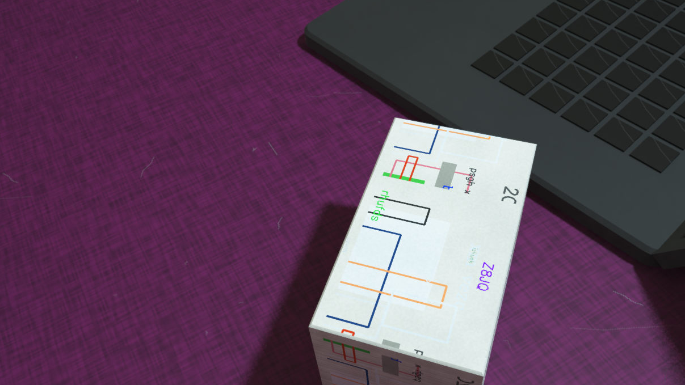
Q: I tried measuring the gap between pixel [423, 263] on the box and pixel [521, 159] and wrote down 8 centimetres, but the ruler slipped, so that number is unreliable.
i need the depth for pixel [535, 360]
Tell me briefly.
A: Roughly 27 centimetres.
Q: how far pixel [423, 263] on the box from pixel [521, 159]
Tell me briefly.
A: roughly 6 centimetres
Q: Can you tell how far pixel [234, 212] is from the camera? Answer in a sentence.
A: It's roughly 33 centimetres from the lens.
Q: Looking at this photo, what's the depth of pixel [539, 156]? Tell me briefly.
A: 32 centimetres or so.
